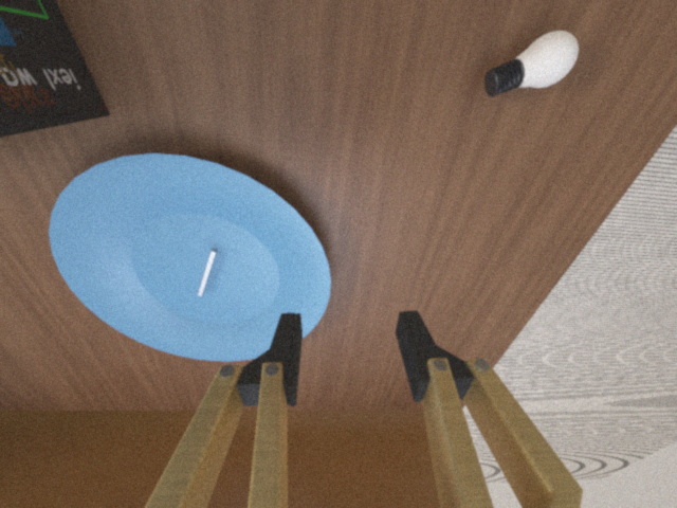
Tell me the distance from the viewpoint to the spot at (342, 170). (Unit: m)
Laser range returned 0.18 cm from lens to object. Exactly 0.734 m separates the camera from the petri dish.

Roughly 0.178 m. The 0.18 cm figure must have the wrong number or unit.

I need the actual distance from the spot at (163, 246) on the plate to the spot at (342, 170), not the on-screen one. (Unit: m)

0.146 m

